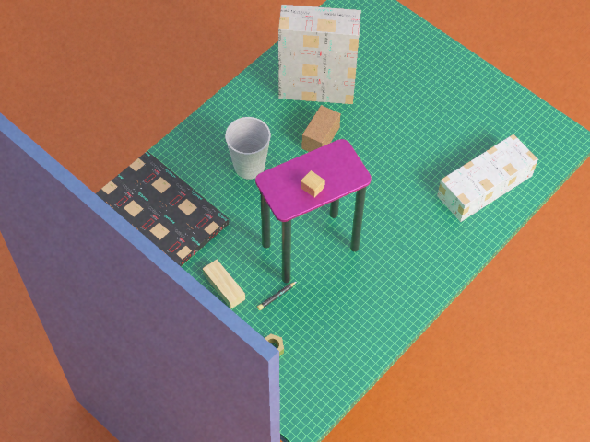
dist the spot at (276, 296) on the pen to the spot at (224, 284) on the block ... 0.1 metres
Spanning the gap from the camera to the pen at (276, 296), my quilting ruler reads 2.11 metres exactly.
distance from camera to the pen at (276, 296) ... 2.11 metres
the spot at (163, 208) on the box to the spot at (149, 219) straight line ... 0.04 metres
